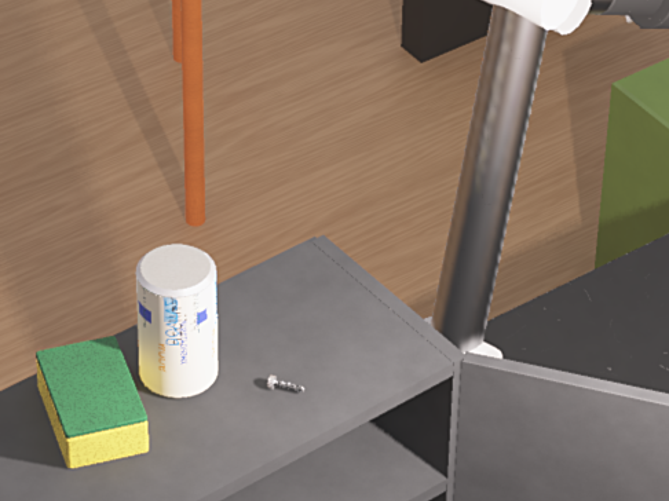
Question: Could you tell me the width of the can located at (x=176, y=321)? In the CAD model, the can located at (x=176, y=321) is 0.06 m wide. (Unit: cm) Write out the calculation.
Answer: Physical span = 6.0 cm (as stated)
No estimate is needed, so the answer is 6.0 cm.
